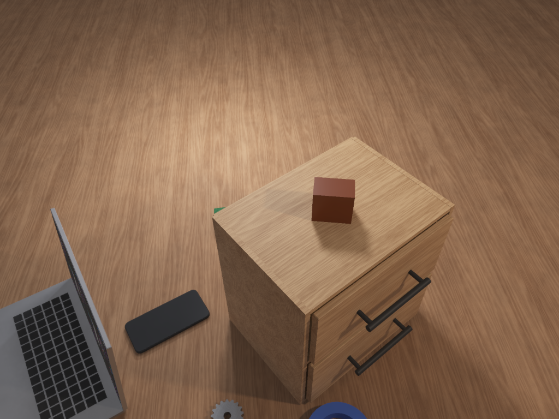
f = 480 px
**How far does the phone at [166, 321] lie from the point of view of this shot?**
Roughly 968 mm.

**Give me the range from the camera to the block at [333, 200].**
Roughly 702 mm.

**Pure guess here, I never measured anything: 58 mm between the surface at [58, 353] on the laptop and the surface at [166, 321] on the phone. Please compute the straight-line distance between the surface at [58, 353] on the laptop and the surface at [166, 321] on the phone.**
Roughly 210 mm.

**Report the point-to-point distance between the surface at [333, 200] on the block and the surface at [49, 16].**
Roughly 1761 mm.

